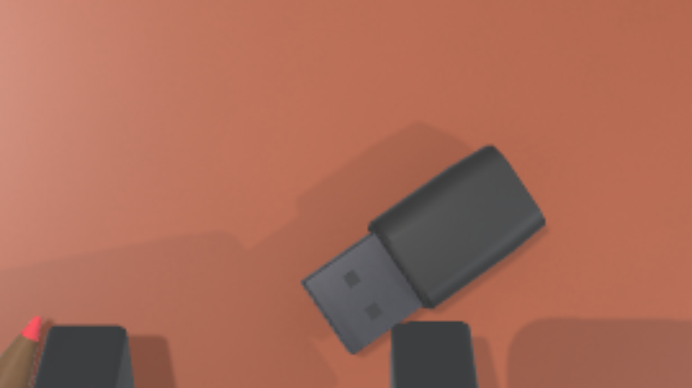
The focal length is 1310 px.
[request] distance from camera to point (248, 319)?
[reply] Around 18.1 cm.
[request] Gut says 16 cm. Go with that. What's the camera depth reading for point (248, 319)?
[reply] Around 18.1 cm.
